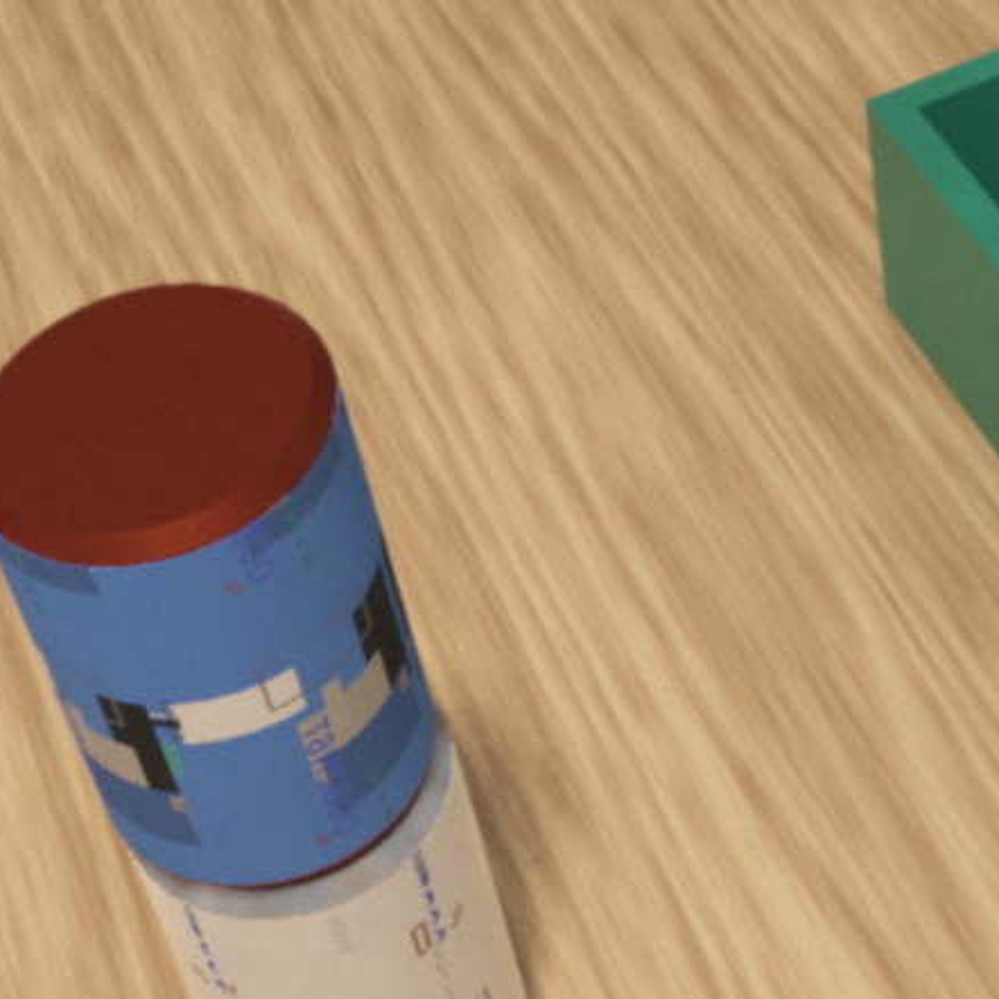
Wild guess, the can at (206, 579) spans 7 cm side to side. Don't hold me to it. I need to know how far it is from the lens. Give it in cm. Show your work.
True size ≈ 7.1 cm
Edge pixels: (35, 644), (380, 528)
Apparent size = √((380 - 35)² + (644 - 528)²) = 364 px
Focal length ≈ 2940 px
Distance from the camera = focal length × true size / apparent size = 2940 × 7.1 / 364 = 57.3 cm
